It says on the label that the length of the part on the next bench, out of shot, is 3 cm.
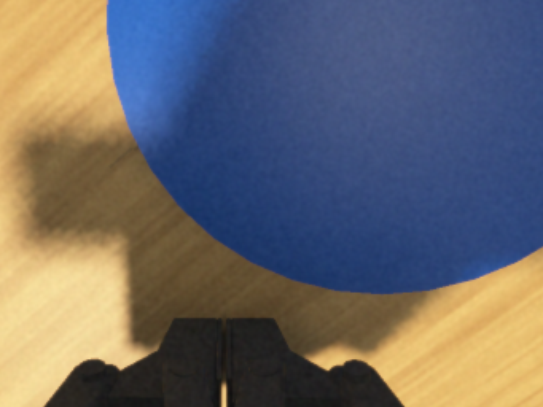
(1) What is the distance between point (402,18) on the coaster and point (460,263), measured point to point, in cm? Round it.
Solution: ~5 cm.
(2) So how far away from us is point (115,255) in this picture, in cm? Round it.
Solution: ~12 cm.
